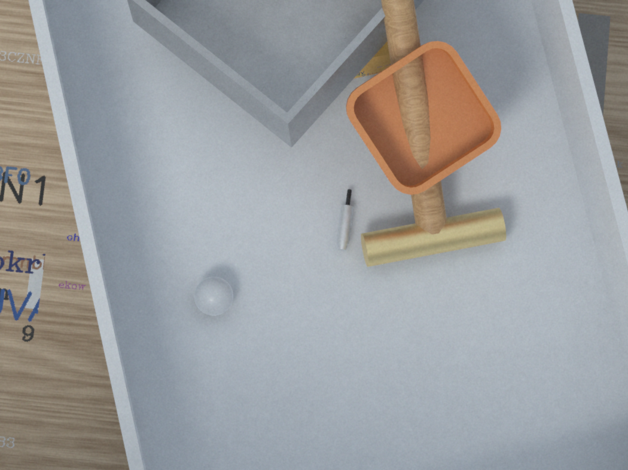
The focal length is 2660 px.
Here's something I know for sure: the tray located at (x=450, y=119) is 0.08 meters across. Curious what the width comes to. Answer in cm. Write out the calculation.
Real size = 8.0 cm (from the question)
There's nothing to calculate: the width is 8.0 cm.
